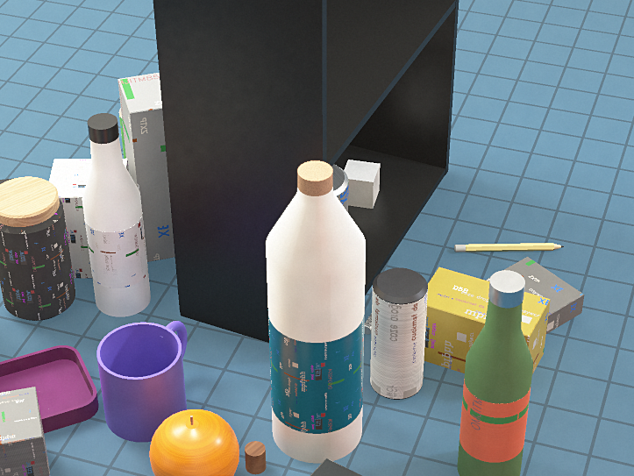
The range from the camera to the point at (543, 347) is 1.48 meters.
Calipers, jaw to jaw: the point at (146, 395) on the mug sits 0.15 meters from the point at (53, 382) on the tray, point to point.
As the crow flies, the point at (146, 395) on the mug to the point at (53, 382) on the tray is 0.15 meters.
